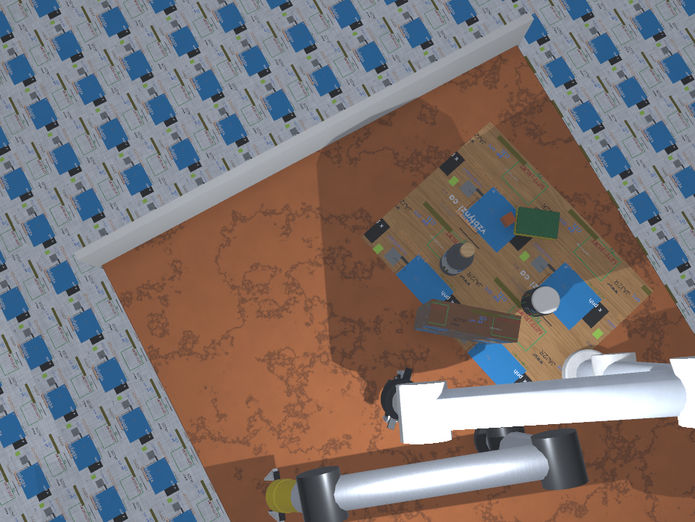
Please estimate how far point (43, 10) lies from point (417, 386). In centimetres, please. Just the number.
228.7
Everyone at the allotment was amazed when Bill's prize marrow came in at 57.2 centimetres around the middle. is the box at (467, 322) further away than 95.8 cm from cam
Yes.
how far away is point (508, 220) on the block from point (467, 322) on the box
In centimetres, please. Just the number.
40.7
